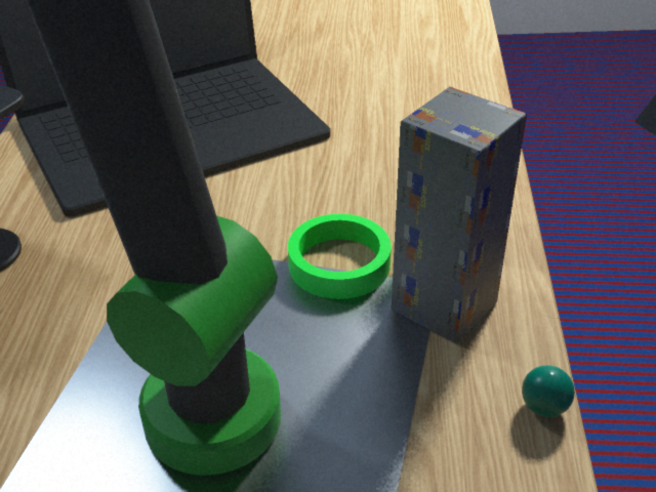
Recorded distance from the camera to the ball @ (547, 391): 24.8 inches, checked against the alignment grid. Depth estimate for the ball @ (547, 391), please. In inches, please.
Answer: From what you told me, 24.8 inches.
